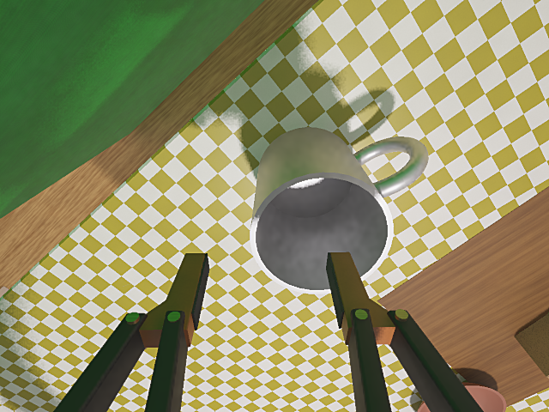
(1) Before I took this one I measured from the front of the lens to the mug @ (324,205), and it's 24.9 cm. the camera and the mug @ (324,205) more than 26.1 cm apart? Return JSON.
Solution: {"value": false}
